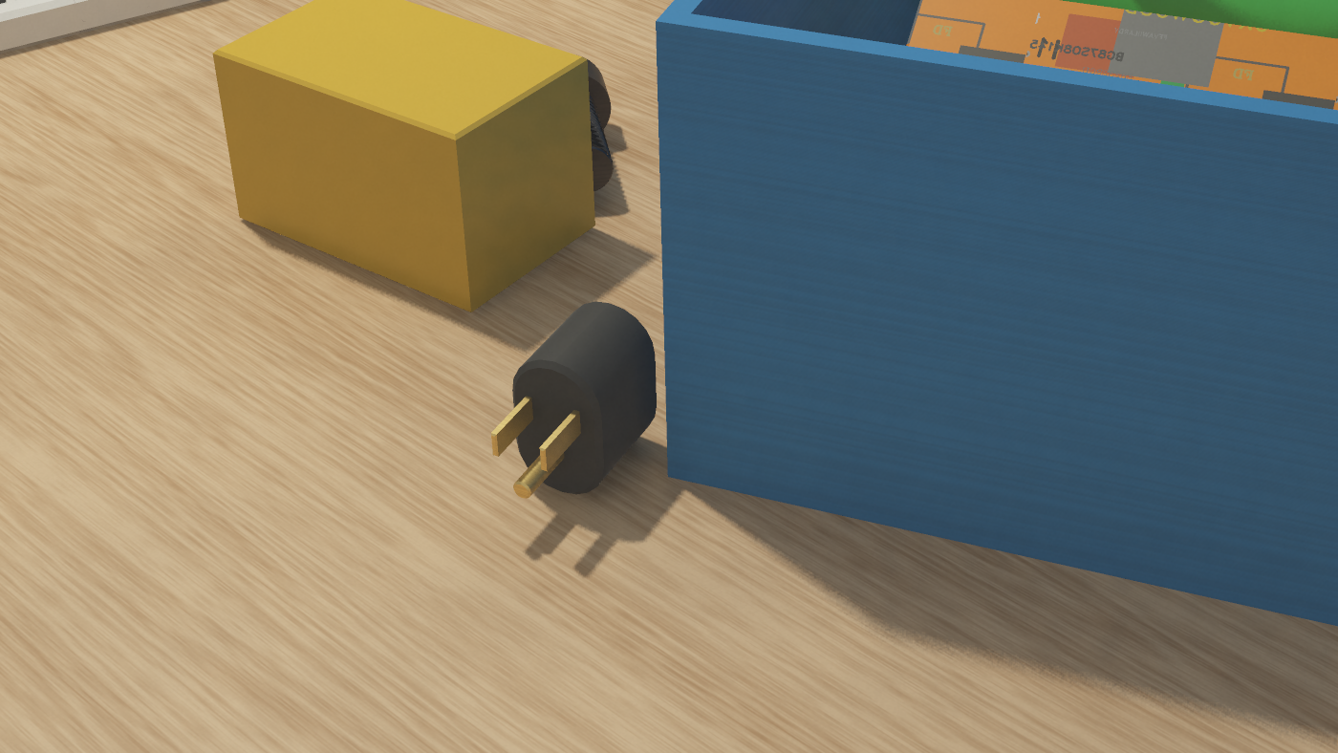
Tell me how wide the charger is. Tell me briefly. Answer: It's about 4.3 centimeters across.
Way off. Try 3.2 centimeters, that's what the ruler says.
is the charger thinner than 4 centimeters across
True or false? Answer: True
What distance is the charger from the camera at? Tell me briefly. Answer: That's 35.4 centimeters.
